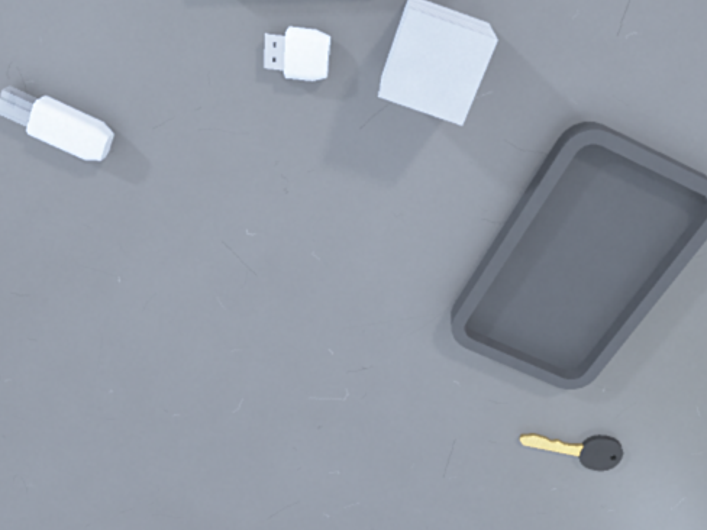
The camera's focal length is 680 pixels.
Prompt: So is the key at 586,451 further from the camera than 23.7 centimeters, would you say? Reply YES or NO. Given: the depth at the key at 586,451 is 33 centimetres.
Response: YES.

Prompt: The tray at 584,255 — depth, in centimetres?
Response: 27.9

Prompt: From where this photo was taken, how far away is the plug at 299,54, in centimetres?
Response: 24.3

